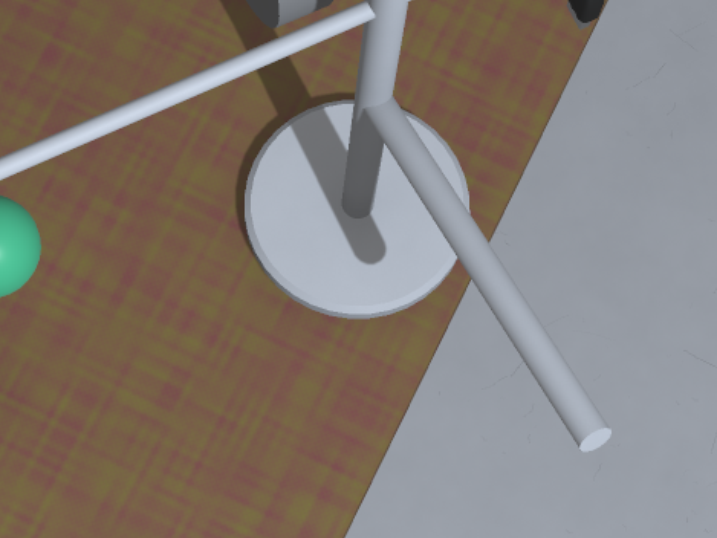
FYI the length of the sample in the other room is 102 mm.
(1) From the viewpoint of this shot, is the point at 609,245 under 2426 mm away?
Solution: Yes.
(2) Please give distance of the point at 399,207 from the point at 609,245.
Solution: 886 mm.
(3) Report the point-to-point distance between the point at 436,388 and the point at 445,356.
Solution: 29 mm.
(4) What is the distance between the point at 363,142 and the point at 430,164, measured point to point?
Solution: 68 mm.
